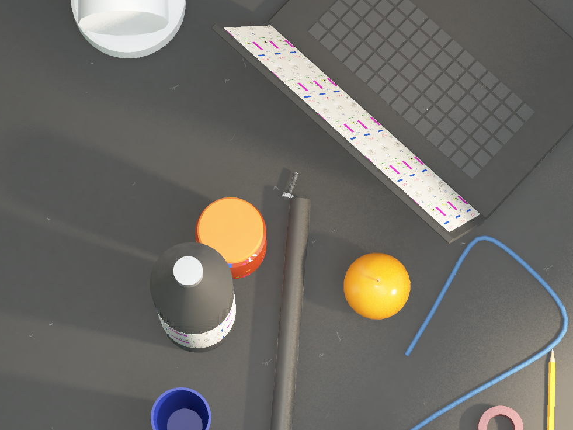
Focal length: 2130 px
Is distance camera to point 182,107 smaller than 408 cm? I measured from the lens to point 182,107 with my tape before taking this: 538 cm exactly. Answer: No
